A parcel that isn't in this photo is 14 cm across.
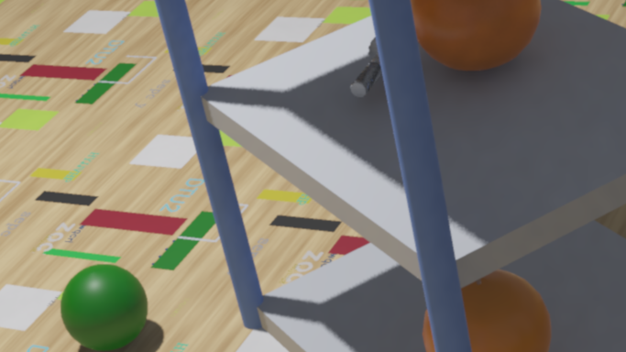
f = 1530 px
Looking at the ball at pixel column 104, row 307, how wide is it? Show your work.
Distance from the camera ≈ 98.1 cm
Endpoints: (60, 307), (148, 307)
Size in pixels = 148 − 60 = 88 px
Actual size = distance from the camera × size in pixels / focal length = 98.1 × 88 / 1530 = 5.6 cm
